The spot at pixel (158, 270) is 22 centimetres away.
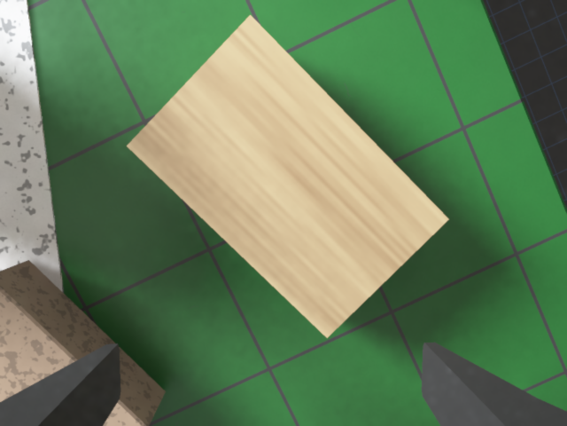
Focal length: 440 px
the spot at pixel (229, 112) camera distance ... 17.7 centimetres
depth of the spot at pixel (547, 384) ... 23 centimetres
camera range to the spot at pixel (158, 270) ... 22 centimetres
